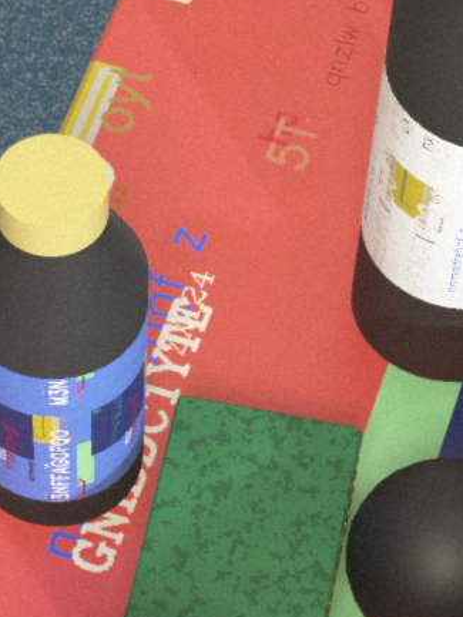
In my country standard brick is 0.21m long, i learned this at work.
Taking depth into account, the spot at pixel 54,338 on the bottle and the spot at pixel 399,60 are 0.12m apart.
